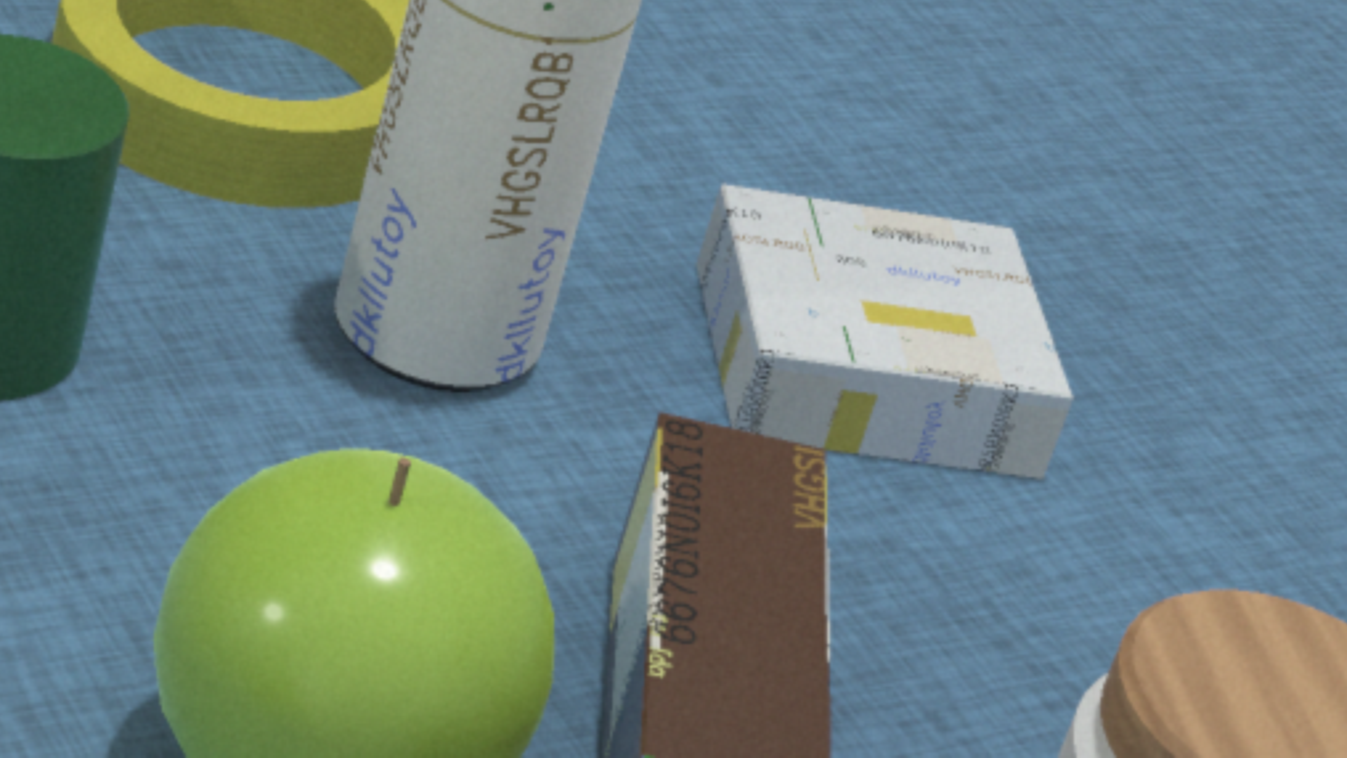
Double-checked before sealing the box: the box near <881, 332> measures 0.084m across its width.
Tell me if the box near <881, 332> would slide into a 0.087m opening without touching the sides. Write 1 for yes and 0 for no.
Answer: 1
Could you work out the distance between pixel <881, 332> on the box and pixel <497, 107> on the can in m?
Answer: 0.118m.
